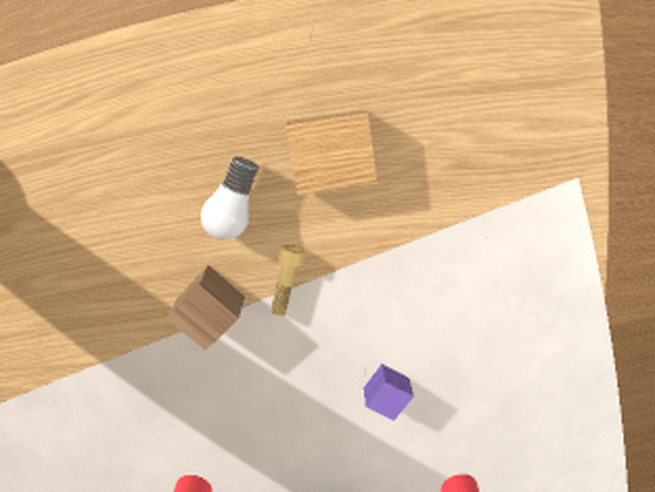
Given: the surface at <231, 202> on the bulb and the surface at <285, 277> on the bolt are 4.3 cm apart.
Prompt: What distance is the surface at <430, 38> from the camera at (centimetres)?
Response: 22.6 cm

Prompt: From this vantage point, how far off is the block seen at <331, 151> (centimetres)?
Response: 22.6 cm

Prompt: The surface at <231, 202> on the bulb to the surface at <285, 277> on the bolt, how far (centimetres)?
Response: 4.3 cm

